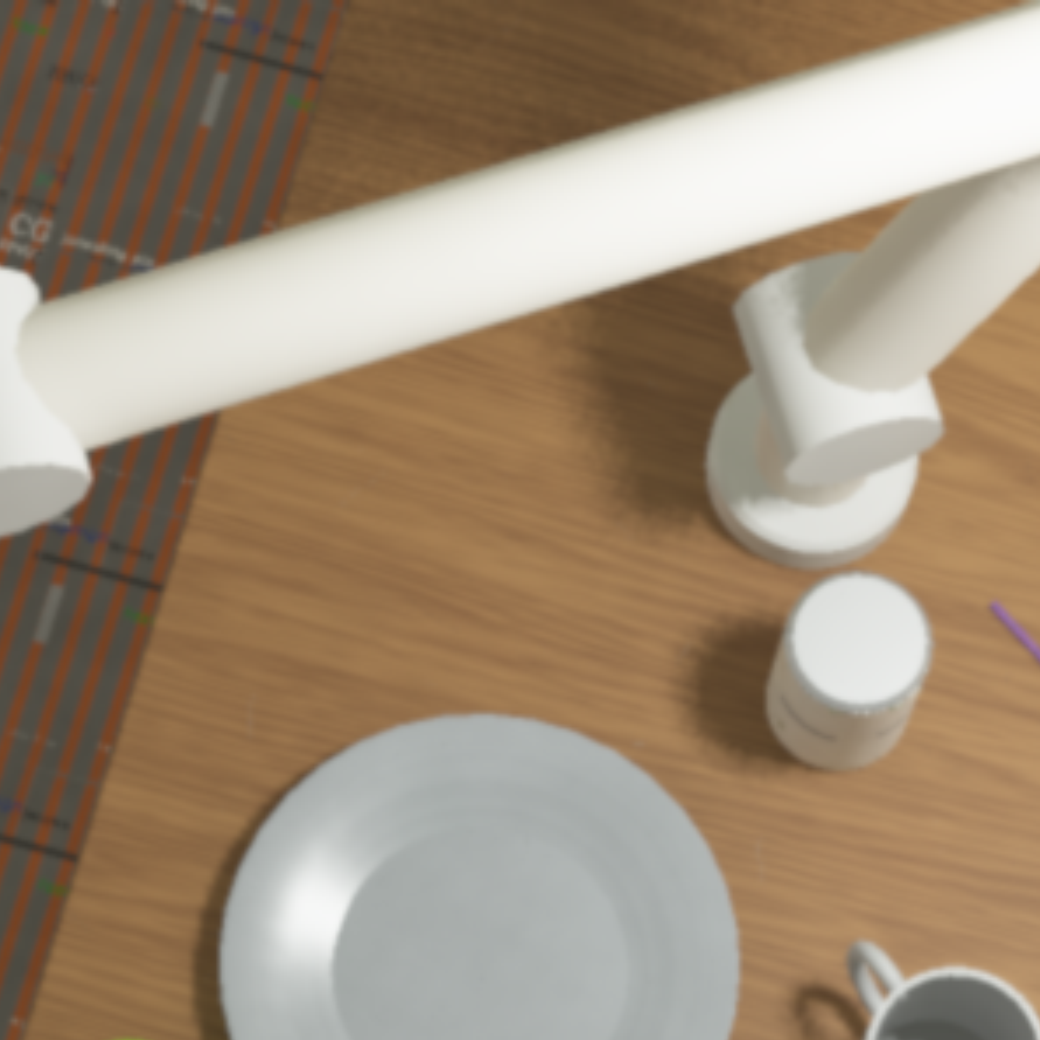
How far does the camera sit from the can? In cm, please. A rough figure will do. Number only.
230
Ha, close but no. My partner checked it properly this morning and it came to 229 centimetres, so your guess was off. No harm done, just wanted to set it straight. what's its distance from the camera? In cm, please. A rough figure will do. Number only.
229
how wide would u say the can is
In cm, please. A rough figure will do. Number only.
7
